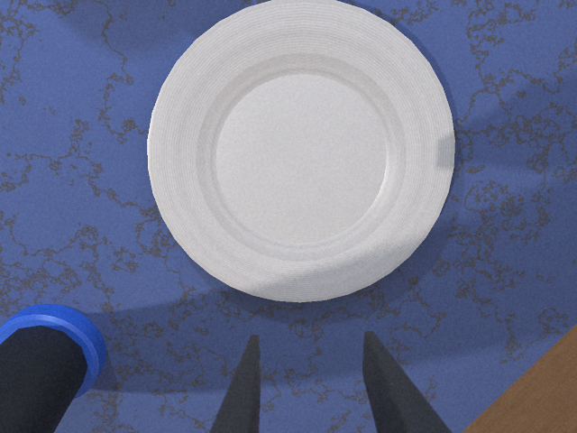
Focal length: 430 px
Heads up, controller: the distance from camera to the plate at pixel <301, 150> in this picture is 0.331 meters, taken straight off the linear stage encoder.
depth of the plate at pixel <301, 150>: 0.331 meters
